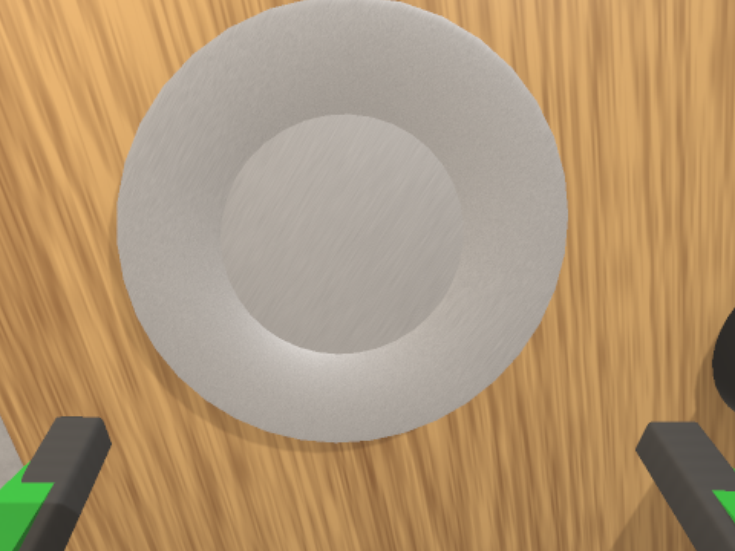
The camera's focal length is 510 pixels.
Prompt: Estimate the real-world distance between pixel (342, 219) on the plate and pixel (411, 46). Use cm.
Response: approximately 7.4 cm

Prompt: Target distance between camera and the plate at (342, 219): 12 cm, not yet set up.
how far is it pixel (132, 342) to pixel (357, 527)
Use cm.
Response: approximately 15.7 cm

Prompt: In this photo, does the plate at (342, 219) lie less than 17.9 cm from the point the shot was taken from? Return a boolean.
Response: false

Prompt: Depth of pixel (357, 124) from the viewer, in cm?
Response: approximately 21.5 cm

